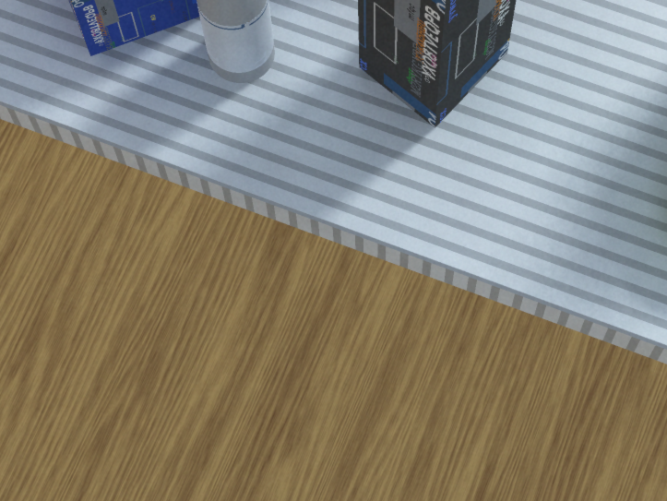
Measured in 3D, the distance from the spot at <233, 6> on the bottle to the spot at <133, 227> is 960 mm.
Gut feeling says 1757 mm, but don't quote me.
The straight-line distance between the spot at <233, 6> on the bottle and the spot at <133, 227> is 960 mm.
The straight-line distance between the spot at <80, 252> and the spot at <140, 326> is 115 mm.
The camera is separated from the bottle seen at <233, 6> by 958 mm.
